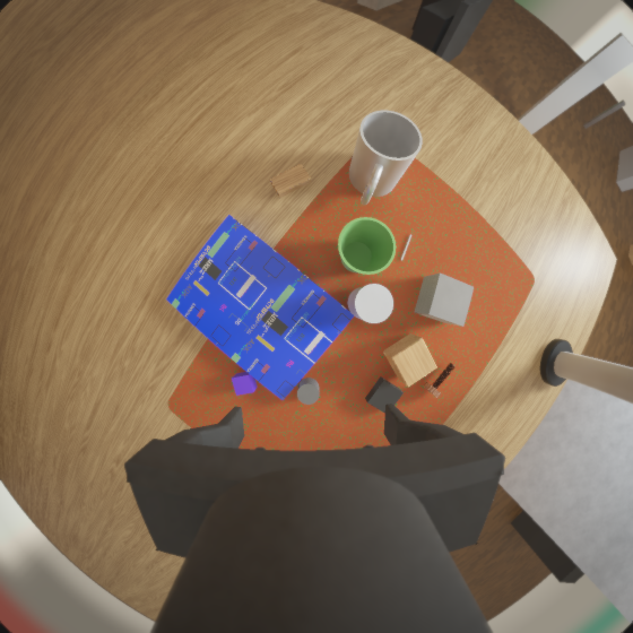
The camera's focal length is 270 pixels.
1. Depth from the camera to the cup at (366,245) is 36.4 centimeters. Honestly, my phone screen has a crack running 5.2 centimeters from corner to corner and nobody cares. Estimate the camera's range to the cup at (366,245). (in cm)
36.4 centimeters.
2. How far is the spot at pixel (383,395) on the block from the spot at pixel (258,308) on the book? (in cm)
20.7 centimeters.
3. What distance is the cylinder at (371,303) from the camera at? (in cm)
30.2 centimeters.
